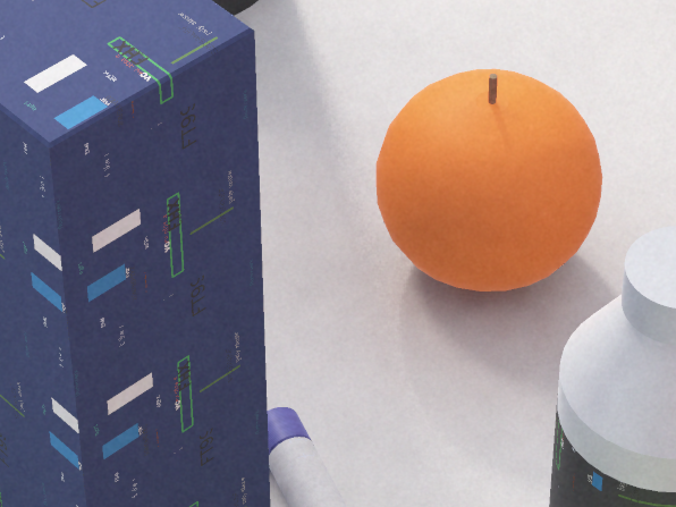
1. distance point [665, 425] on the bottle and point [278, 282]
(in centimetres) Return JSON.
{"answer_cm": 20.5}
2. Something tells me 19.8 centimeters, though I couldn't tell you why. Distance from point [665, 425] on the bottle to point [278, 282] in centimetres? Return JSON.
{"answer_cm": 20.5}
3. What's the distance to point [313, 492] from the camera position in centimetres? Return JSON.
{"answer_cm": 78.2}
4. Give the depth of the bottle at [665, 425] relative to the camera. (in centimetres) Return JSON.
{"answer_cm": 68.9}
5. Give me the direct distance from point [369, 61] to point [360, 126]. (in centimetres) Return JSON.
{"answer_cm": 3.4}
